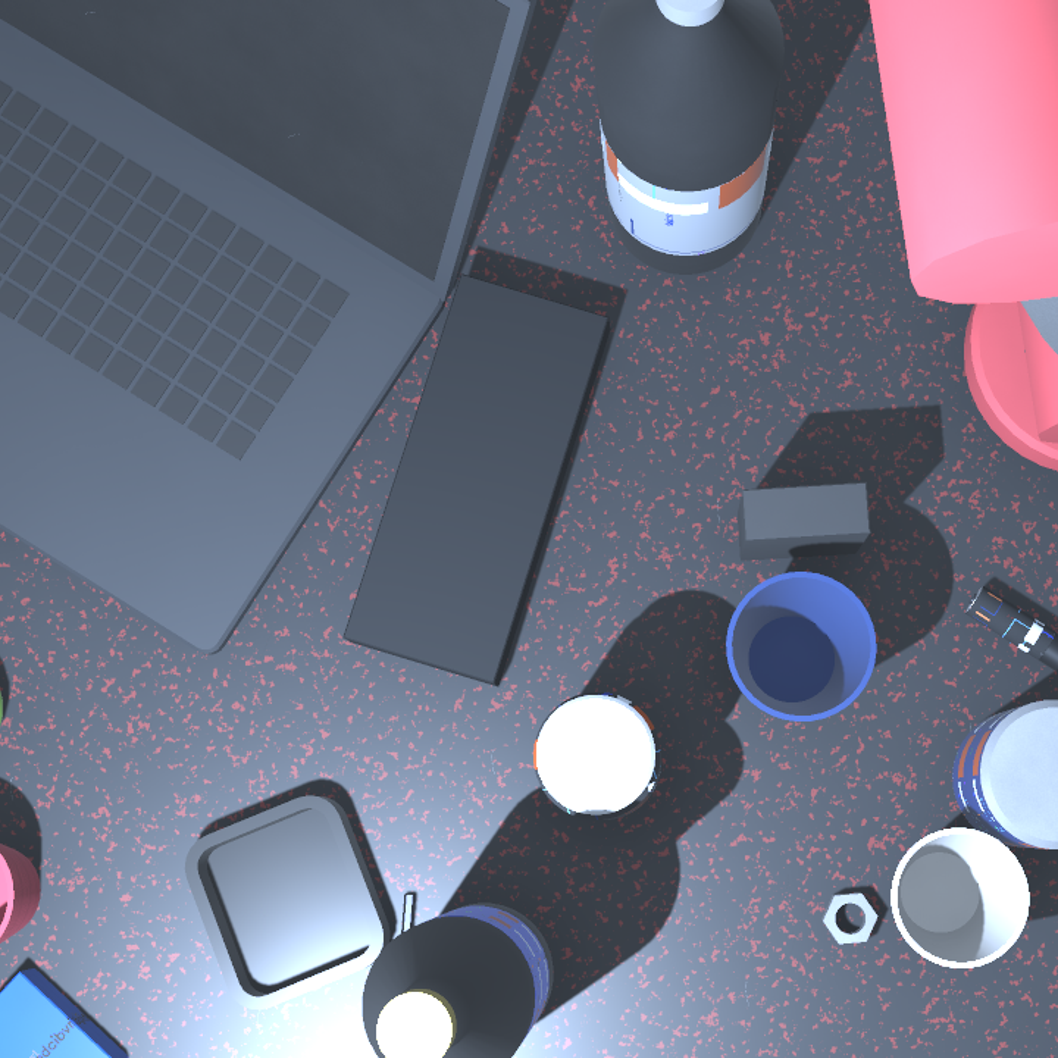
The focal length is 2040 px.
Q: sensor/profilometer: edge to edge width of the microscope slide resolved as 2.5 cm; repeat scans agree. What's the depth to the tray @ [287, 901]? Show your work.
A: Actual size ≈ 9.0 cm
Endpoints: (207, 932), (368, 870)
Size in the image = √((368 - 207)² + (932 - 870)²) = 173 px
Distance from the camera = focal length × actual size / size in the image = 2040 × 9.0 / 173 = 106.1 cm
